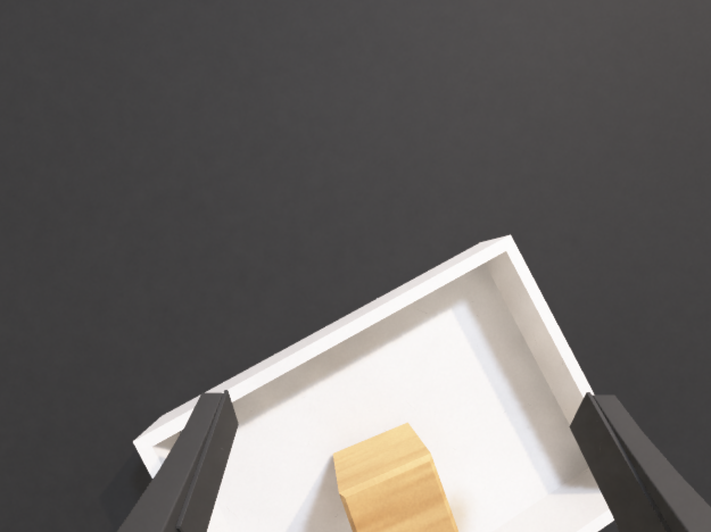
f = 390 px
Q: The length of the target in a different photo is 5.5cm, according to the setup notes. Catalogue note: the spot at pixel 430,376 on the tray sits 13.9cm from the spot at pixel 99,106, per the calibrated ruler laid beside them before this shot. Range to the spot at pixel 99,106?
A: 12.3cm
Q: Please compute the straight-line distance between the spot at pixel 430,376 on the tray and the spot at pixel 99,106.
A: 13.9cm
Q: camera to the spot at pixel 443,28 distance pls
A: 13.9cm
